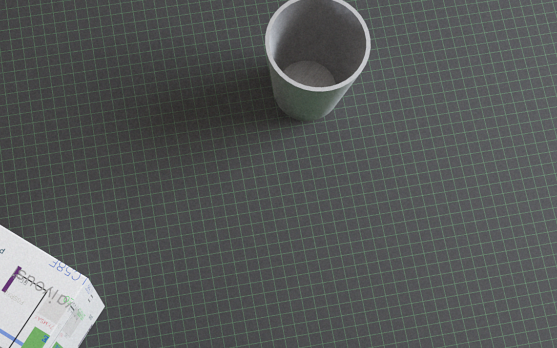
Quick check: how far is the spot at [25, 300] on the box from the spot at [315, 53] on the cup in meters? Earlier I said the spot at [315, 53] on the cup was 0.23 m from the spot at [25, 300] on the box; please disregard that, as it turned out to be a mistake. 0.31 m.
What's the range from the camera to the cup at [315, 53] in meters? 0.85 m.
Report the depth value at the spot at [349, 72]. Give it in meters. 0.82 m.
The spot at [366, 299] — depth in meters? 0.81 m.
